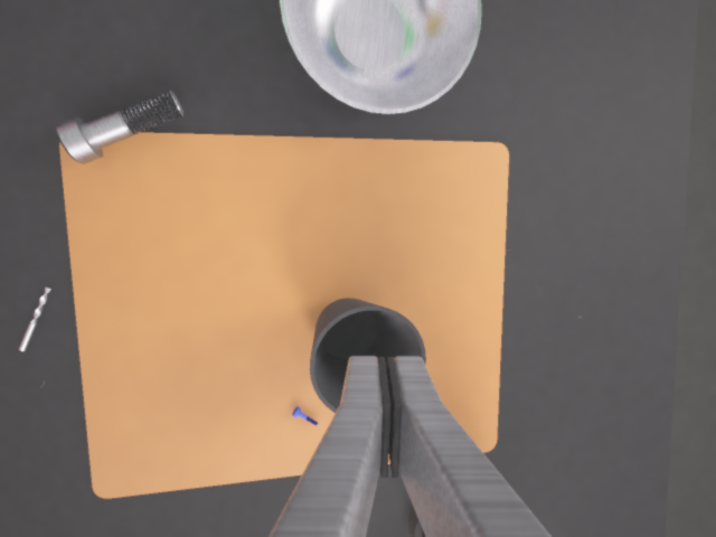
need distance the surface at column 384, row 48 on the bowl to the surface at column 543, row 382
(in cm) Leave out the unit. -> 35.9
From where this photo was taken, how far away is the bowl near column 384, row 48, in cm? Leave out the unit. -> 36.3
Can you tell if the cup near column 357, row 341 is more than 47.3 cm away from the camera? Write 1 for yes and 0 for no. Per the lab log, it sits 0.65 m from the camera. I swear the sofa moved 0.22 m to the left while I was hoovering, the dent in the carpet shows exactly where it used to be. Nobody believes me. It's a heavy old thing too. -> 1
